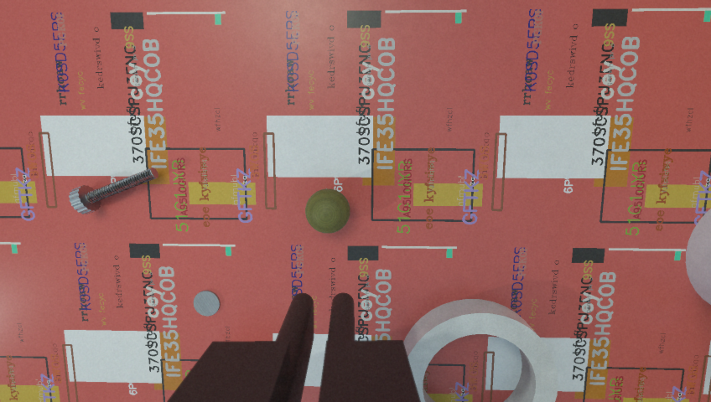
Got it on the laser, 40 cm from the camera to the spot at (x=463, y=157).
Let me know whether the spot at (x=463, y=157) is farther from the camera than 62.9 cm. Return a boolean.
false
